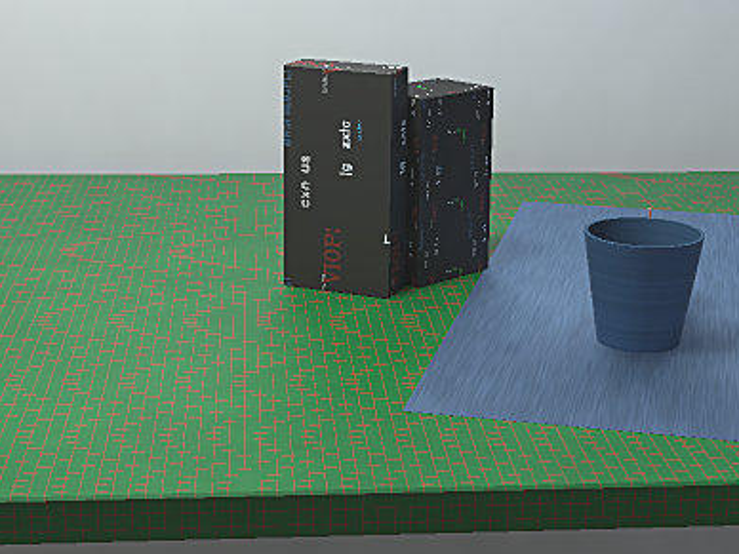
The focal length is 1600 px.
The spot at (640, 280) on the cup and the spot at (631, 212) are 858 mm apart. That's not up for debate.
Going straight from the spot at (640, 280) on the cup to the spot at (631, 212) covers 858 mm.
